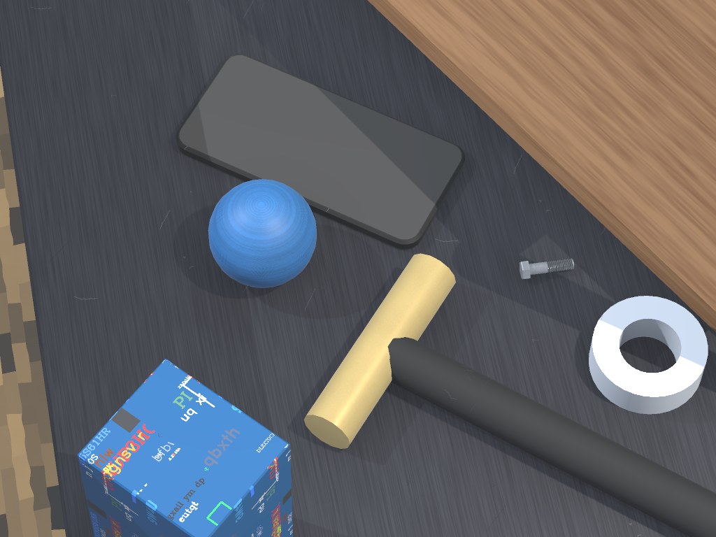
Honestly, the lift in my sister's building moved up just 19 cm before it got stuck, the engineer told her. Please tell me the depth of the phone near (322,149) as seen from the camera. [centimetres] 124
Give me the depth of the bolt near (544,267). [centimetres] 120
